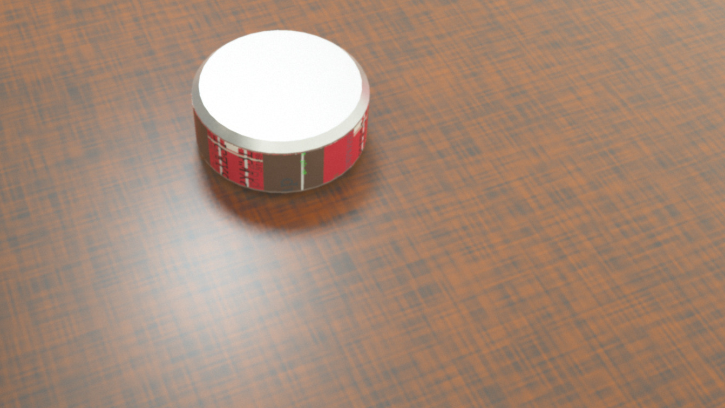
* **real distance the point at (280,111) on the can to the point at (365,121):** 4.2 cm
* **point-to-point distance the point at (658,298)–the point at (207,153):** 21.9 cm
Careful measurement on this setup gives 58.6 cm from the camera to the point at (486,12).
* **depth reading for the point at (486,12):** 58.6 cm
